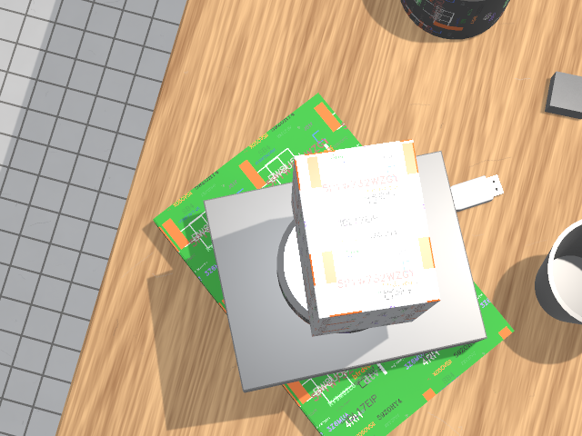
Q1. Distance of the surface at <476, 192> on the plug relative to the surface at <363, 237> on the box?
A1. approximately 9.9 inches

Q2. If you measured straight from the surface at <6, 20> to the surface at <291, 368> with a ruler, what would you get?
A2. approximately 42.7 inches

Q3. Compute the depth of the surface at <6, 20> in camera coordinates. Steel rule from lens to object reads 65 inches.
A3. 65 inches

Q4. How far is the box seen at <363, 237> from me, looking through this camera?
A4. approximately 23.2 inches

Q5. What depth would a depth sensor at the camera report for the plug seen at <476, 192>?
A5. approximately 32.1 inches

